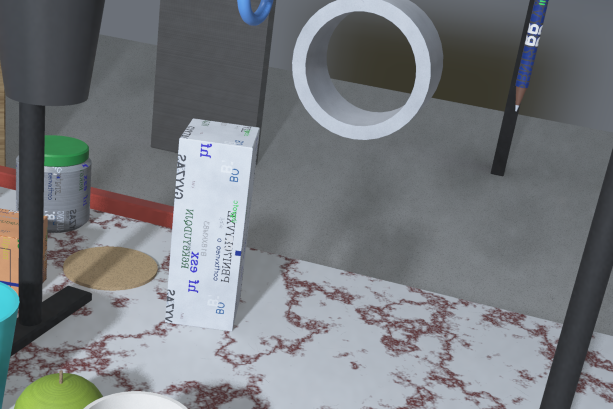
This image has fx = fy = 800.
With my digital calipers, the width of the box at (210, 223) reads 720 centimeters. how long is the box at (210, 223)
20.9 centimeters.
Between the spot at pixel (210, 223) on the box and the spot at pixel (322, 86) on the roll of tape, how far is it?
25.2 centimeters.
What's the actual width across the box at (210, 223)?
About 7.3 centimeters, going by the photo. Is 720 centimeters a typo?
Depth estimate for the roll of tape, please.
56.7 centimeters.
